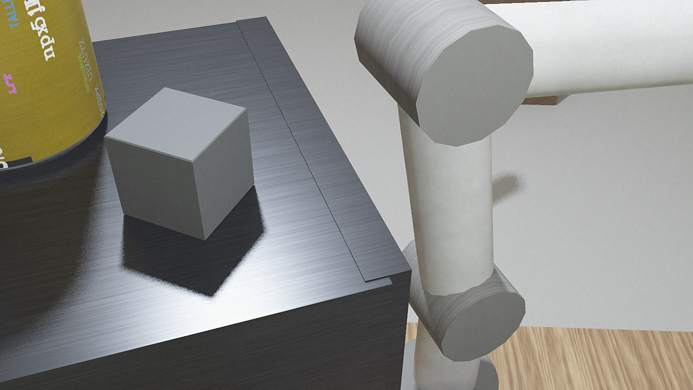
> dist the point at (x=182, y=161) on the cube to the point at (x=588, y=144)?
Around 2188 mm.
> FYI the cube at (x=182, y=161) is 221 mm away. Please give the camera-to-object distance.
221 mm.
